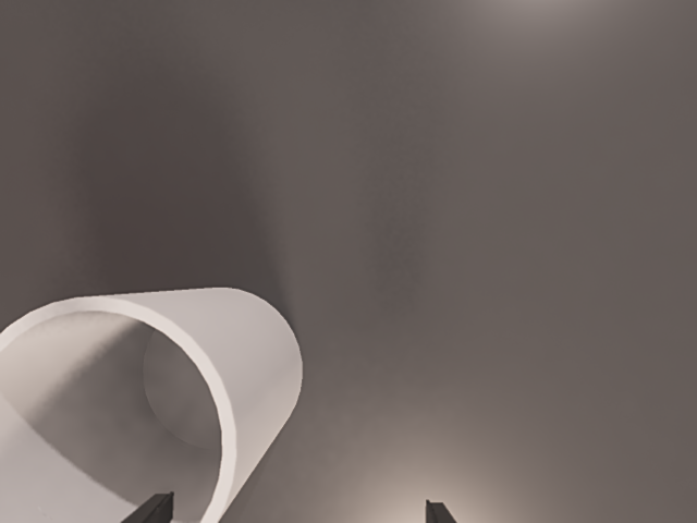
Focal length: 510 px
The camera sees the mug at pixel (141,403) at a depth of 19.2 cm.
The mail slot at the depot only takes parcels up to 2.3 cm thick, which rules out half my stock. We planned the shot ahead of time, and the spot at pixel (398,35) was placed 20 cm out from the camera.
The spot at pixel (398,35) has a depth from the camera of 20 cm.
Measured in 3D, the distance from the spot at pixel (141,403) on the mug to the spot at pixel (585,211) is 18.4 cm.
